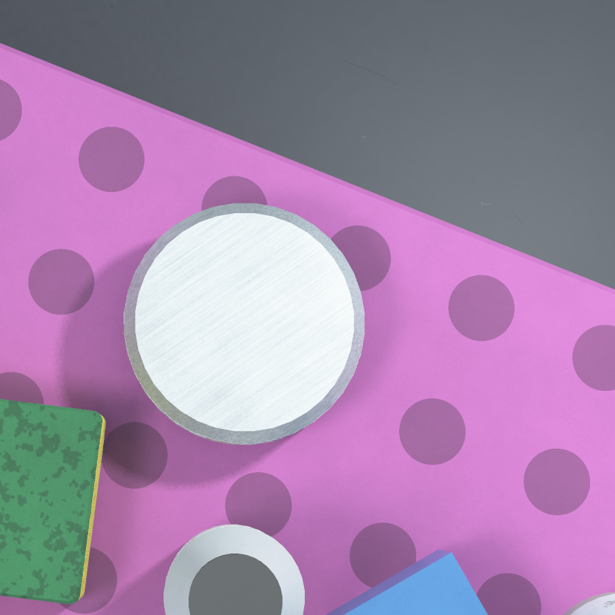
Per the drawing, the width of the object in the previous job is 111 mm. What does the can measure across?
Looks like 84 mm.
